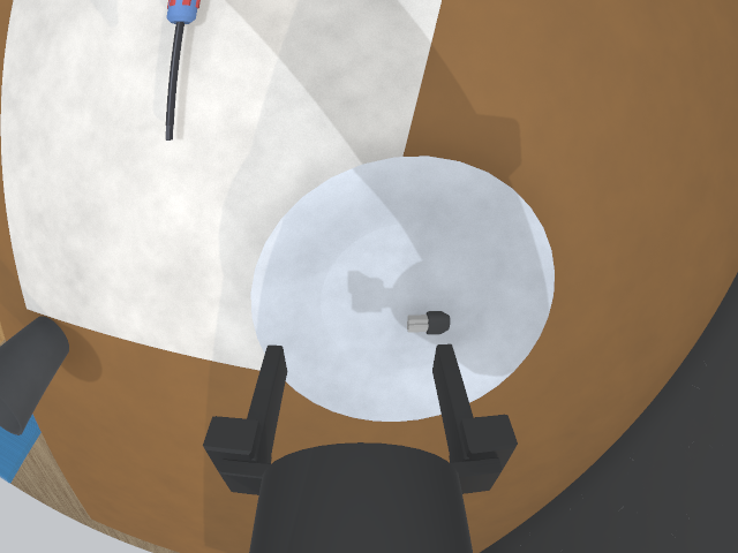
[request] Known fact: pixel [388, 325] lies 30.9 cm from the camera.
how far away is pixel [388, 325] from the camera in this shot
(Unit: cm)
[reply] From what you told me, 30.9 cm.
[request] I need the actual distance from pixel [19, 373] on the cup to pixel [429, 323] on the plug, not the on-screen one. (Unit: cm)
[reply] Straight line: 40.1 cm.
